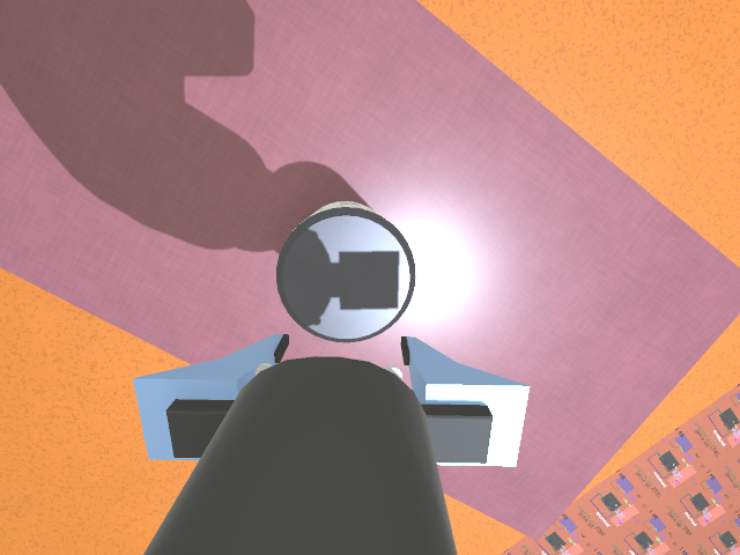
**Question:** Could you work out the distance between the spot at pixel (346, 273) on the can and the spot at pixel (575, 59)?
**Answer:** 25.1cm

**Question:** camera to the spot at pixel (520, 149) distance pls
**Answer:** 28.2cm

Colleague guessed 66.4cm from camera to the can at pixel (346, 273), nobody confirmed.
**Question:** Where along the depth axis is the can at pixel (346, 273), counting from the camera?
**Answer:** 18.3cm

